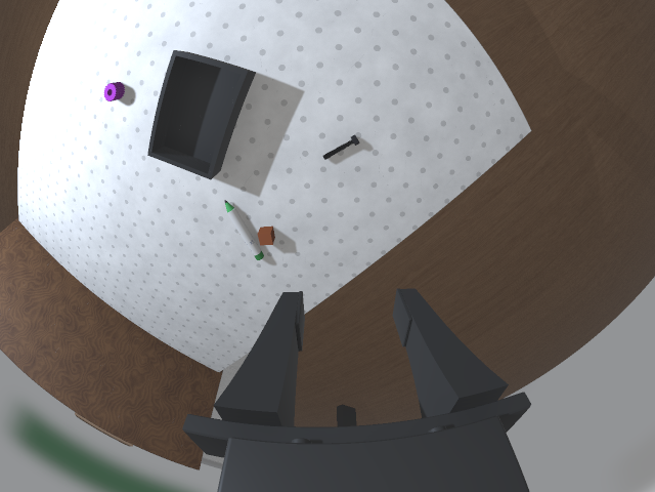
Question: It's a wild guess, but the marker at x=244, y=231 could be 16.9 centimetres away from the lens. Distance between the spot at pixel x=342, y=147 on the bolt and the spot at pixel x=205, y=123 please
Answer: 20.4 centimetres

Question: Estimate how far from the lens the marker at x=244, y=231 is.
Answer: 41.7 centimetres

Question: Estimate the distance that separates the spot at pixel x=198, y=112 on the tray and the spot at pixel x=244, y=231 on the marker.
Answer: 20.3 centimetres

